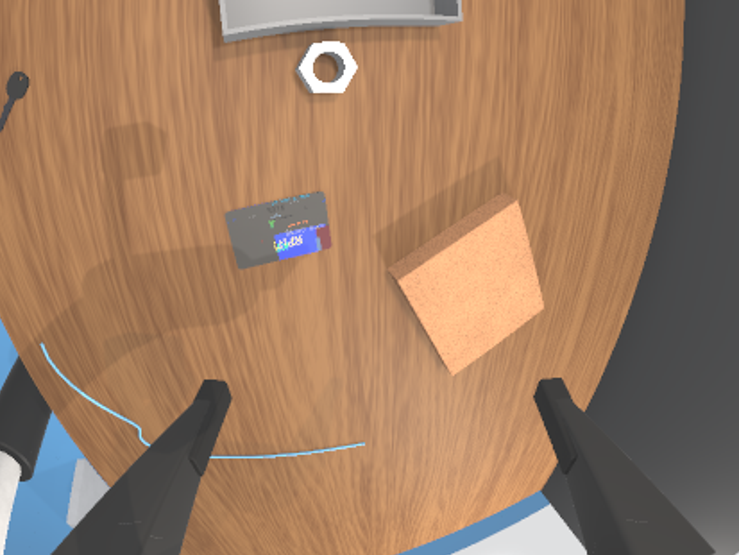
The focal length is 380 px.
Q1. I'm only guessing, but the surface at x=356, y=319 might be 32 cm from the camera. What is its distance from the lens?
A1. 39 cm

